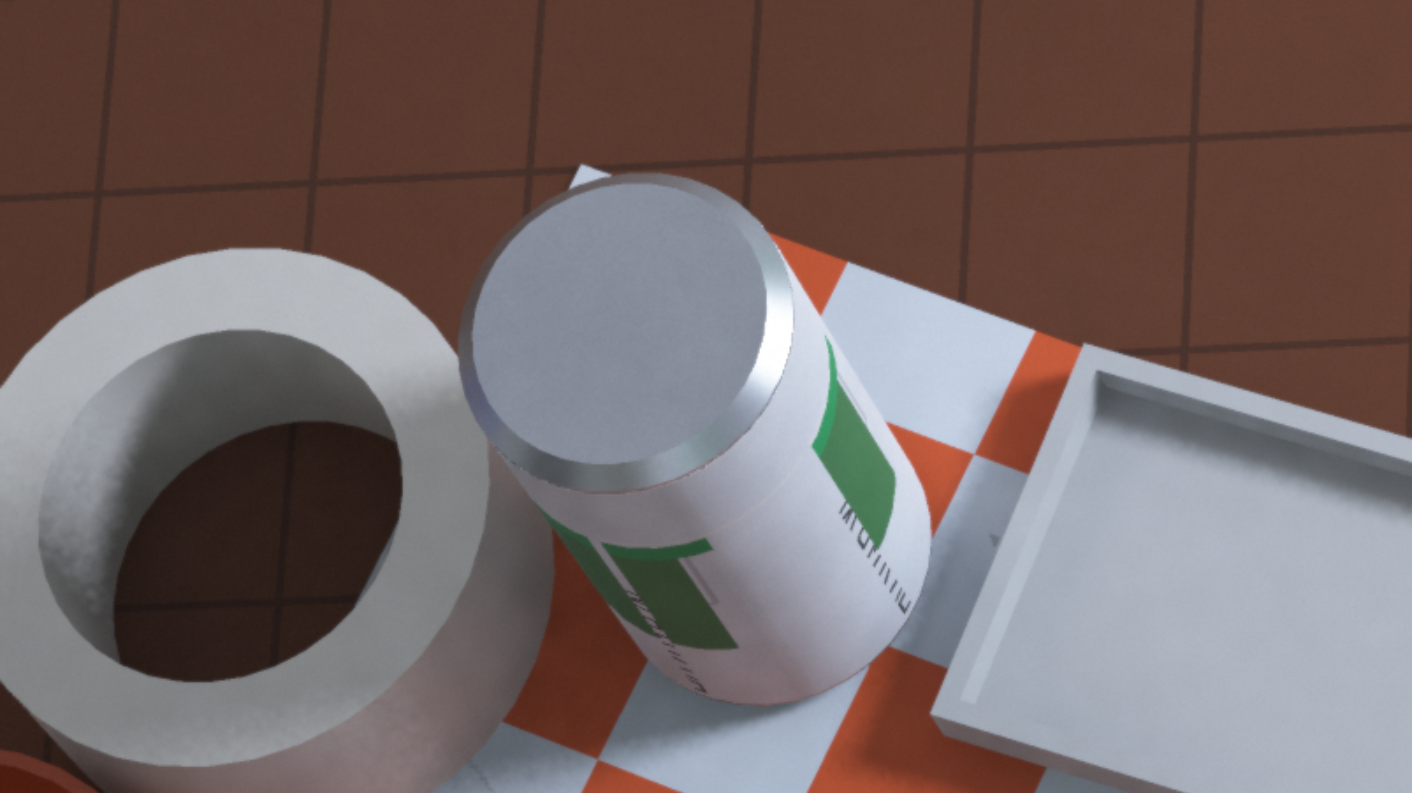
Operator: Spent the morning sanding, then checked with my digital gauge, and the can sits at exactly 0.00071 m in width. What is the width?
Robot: 0.00071 m can't be right. It looks like about 0.06 m.
